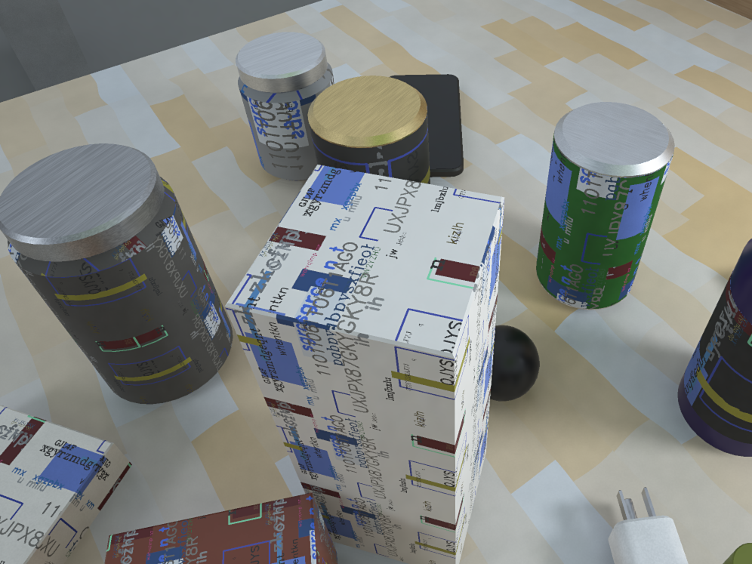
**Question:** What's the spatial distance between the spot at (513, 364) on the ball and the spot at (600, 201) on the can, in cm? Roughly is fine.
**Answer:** Roughly 10 cm.

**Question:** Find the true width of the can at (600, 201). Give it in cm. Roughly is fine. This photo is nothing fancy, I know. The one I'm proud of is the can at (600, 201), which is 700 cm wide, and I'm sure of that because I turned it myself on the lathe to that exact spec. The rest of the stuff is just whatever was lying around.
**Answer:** 700 cm can't be right. It looks like about 6 cm.

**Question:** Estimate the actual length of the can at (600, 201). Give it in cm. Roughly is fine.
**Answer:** 13 cm end to end.

